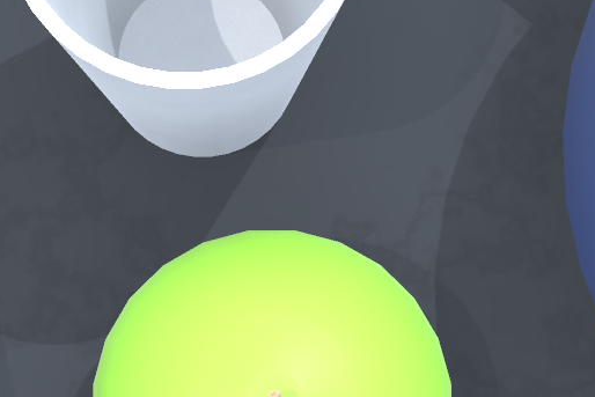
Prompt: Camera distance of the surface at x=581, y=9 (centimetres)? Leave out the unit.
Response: 43.5

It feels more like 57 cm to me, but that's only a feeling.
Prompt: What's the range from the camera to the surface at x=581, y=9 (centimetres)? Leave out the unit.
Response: 43.5

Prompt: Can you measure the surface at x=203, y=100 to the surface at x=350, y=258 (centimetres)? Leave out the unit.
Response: 6

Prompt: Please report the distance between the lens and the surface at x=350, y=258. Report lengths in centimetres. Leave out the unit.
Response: 37

